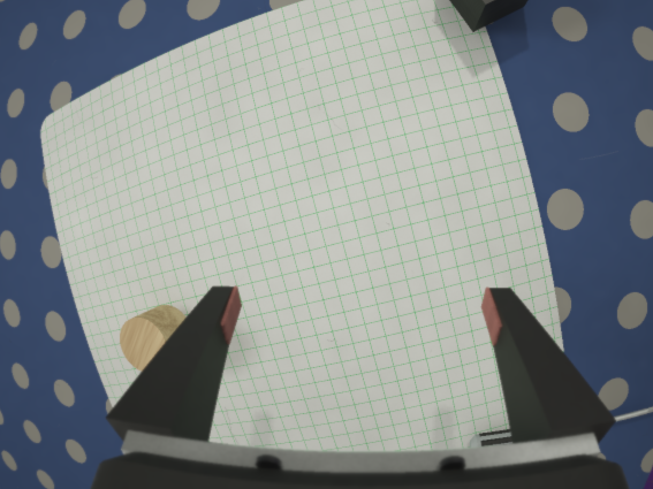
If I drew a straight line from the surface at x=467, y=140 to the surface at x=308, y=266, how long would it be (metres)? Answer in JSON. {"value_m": 0.099}
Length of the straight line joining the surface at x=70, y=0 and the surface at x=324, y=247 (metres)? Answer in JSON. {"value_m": 0.243}
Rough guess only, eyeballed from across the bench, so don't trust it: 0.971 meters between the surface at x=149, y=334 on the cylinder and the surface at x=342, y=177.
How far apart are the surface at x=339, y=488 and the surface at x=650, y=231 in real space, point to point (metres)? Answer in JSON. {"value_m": 0.211}
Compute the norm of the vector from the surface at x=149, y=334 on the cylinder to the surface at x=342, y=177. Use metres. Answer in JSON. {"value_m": 0.124}
